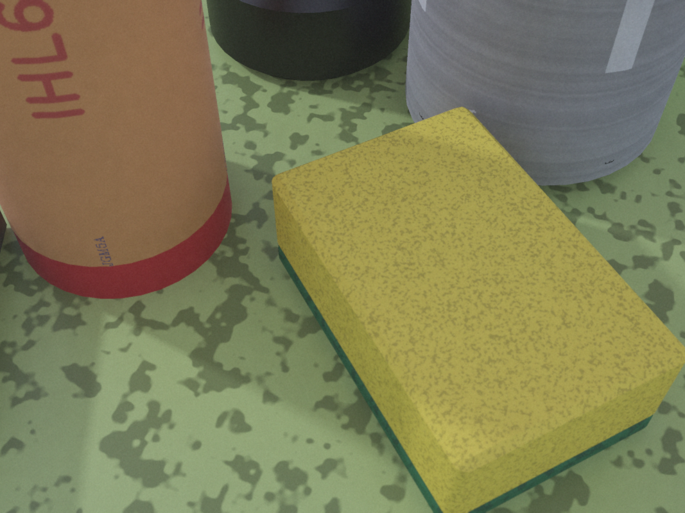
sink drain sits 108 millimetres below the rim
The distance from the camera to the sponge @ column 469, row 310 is 196 millimetres.
